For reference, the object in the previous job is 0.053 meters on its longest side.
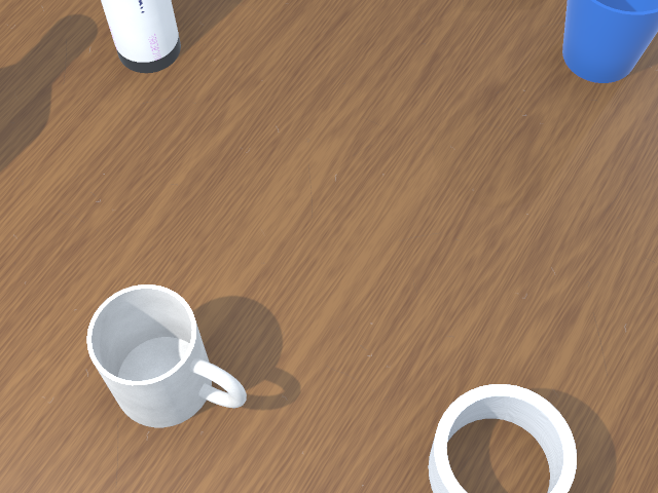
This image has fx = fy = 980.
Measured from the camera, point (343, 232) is 0.773 meters away.
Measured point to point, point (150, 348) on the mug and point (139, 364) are 0.014 meters apart.
